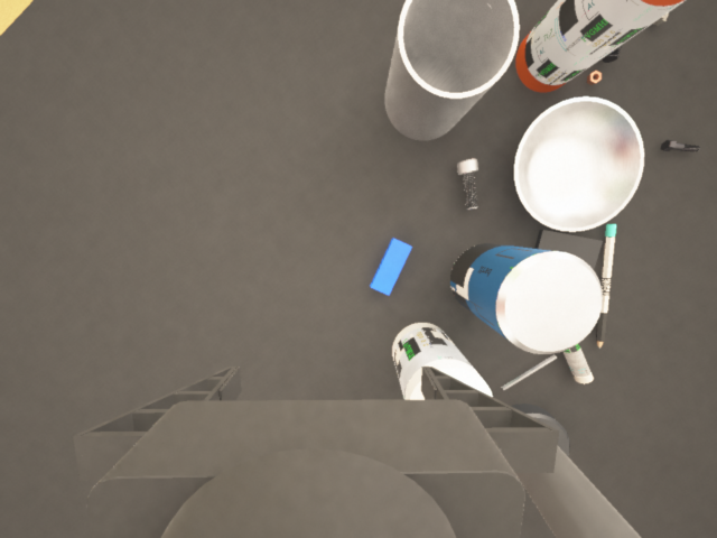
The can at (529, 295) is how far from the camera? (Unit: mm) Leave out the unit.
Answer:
195
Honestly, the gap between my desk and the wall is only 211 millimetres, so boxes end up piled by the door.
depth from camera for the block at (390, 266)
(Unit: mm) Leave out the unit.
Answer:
291
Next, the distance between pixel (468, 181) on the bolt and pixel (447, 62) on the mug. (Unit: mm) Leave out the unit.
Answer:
113
